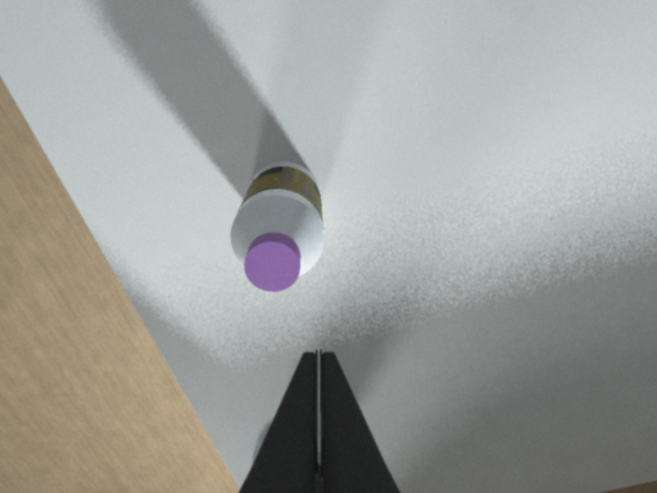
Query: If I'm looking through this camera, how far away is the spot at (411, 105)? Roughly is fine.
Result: 31 cm
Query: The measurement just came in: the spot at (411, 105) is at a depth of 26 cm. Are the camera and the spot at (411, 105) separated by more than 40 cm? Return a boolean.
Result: false
